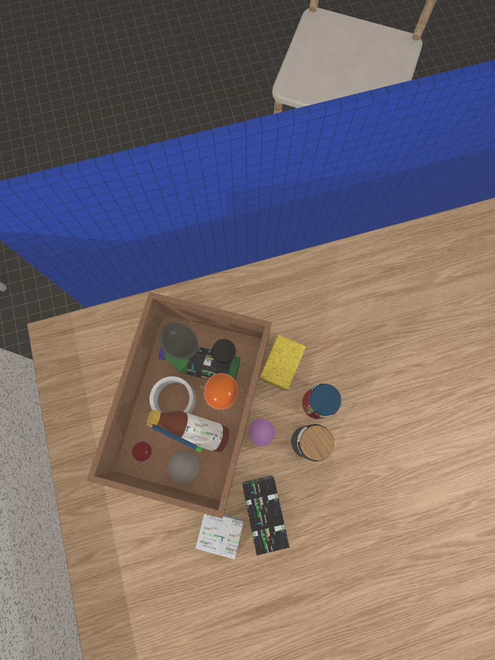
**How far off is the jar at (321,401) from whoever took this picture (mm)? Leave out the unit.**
827

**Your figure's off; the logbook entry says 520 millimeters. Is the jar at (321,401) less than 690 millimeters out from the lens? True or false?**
true

